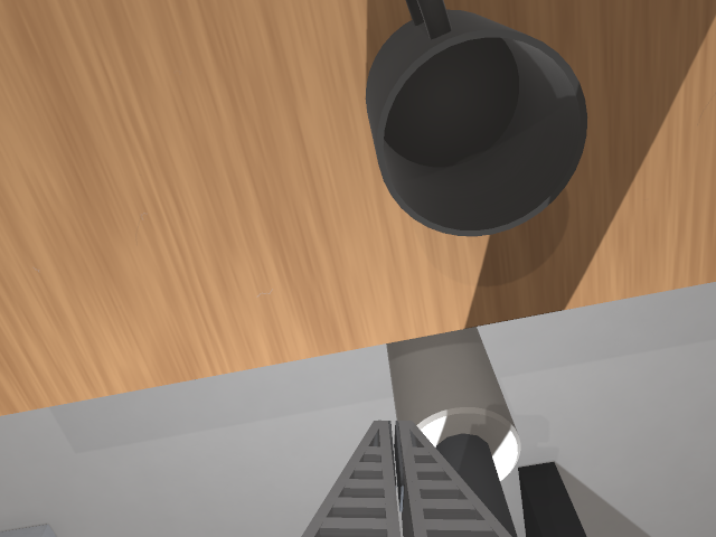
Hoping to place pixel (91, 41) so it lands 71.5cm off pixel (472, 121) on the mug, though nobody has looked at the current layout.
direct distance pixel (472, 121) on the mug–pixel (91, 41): 22.1cm
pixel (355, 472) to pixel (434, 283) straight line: 30cm
